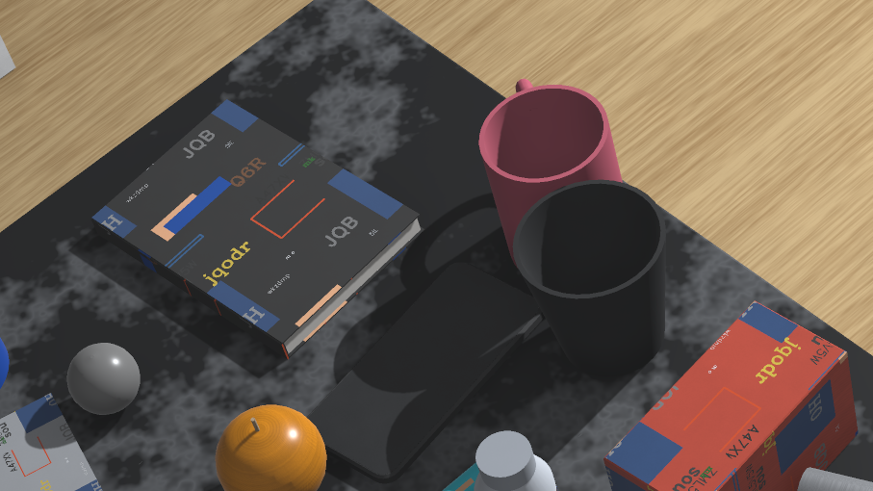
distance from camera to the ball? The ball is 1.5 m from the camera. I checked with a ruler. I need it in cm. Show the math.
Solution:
Depth = 150.0 cm (given)
There's nothing to calculate: the depth is 150.0 cm.
